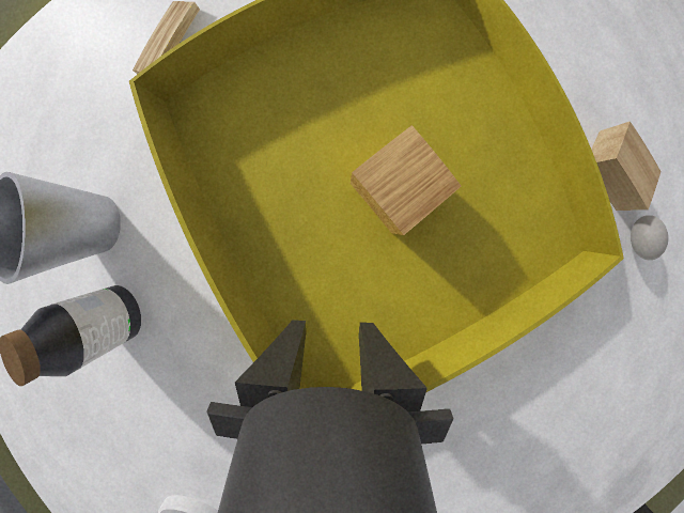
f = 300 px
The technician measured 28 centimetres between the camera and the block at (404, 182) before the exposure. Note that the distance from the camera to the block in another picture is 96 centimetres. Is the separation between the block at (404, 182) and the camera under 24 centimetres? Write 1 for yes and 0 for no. 0
